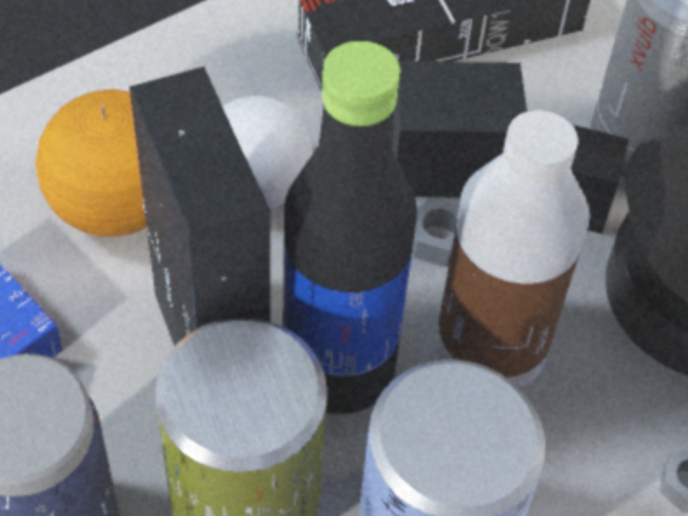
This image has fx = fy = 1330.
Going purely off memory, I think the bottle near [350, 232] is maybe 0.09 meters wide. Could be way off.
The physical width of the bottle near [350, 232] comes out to 0.06 meters.
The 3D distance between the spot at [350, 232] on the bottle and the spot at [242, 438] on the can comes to 0.1 meters.
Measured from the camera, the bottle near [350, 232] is 0.57 meters away.
